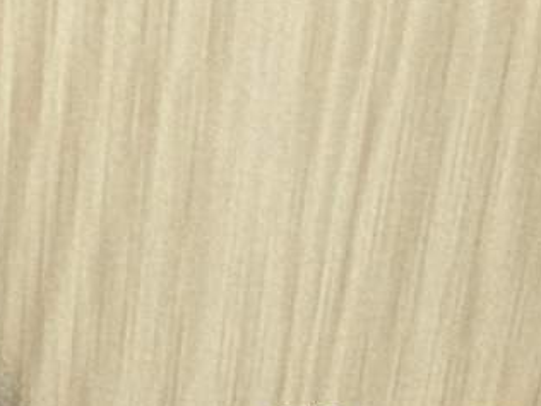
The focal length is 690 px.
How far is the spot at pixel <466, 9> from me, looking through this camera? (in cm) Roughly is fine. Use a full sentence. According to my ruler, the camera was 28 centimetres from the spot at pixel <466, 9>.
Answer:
The camera sees the spot at pixel <466, 9> at a depth of 28 centimetres.
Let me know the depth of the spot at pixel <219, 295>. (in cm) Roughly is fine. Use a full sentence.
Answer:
In camera coordinates, the spot at pixel <219, 295> has a depth of 30 centimetres.
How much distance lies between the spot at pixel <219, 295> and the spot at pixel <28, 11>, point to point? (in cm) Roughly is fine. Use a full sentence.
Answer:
From the spot at pixel <219, 295> to the spot at pixel <28, 11> it is 14 centimetres.
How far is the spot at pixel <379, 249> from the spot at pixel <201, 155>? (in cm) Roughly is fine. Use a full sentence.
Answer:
The straight-line distance between the spot at pixel <379, 249> and the spot at pixel <201, 155> is 9 centimetres.
